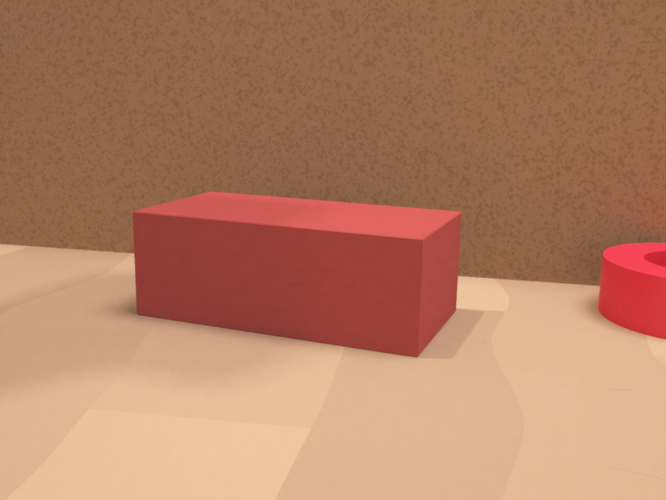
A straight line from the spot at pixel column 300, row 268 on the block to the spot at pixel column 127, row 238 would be 5 inches long.
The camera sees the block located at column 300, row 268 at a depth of 9 inches.
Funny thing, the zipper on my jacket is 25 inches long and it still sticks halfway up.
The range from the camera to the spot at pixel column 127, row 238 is 13 inches.
